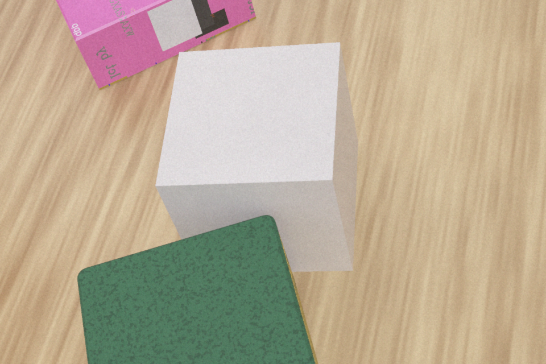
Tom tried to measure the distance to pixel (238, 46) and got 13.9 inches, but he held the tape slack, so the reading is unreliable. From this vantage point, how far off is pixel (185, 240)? About 11.5 inches.
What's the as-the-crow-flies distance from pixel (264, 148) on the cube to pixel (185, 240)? About 1.4 inches.
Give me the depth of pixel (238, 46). About 15.3 inches.
